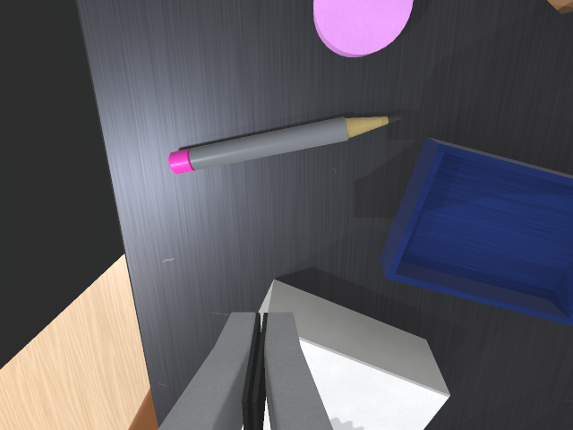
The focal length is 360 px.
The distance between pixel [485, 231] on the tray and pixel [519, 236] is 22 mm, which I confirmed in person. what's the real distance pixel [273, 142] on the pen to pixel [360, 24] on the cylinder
~76 mm
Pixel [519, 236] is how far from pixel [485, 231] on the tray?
22 mm
